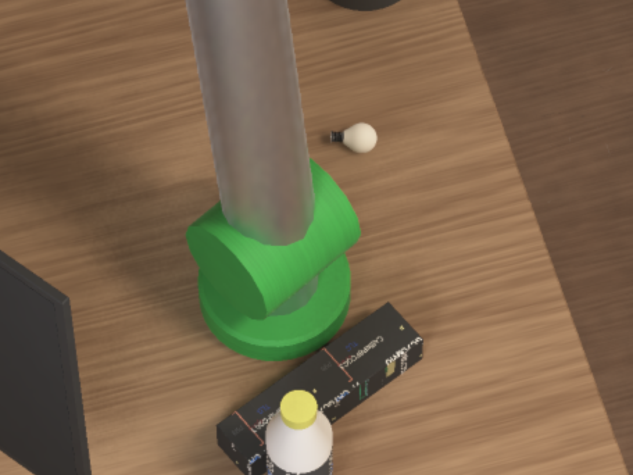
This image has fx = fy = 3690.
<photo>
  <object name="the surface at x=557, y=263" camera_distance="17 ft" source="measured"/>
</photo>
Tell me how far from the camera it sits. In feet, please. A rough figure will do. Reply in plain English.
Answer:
It's 17 ft.
